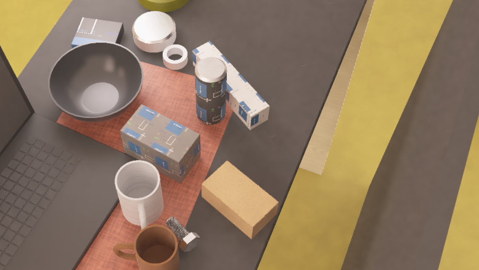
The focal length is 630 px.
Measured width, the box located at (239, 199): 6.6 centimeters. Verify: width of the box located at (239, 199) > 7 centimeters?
No.
